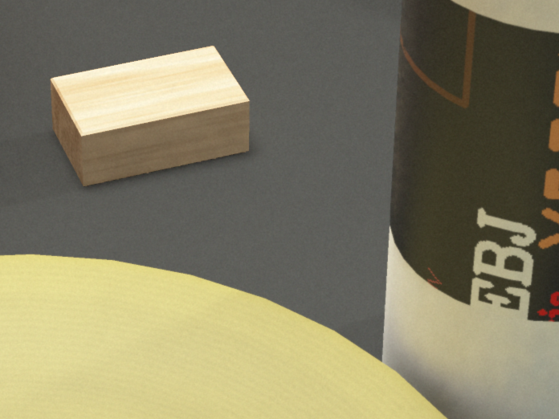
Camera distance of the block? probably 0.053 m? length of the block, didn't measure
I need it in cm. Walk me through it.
Real size ≈ 4.6 cm
Edge pixels: (56, 134), (245, 96)
Size in the image = sqrt((245 - 56)^2 + (134 - 96)^2) = 193 px
Focal length ≈ 2420 px
Distance from the camera = focal length * real size / size in the image = 2420 * 4.6 / 193 = 57.7 cm
